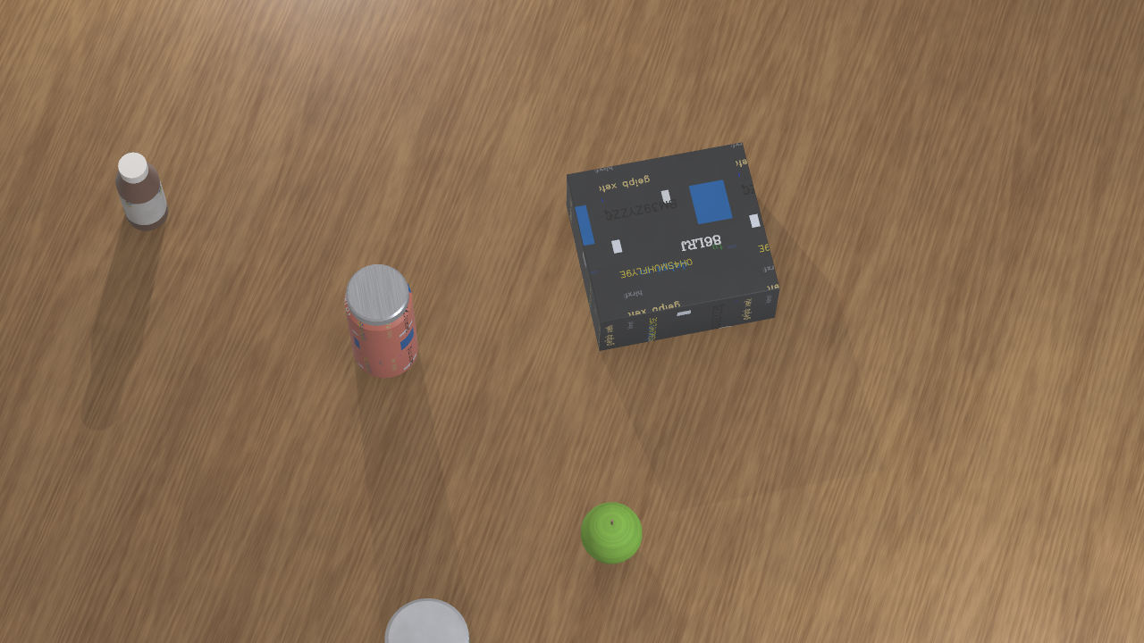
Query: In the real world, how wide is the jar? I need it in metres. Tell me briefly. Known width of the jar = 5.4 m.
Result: 5.4 m can't be right. It looks like about 0.07 m.
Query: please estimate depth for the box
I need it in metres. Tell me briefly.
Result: The box sits about 2.96 m away.
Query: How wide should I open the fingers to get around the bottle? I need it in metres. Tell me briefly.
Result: 0.05 m, roughly.
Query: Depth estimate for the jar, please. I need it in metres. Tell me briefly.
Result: Roughly 2.85 m.
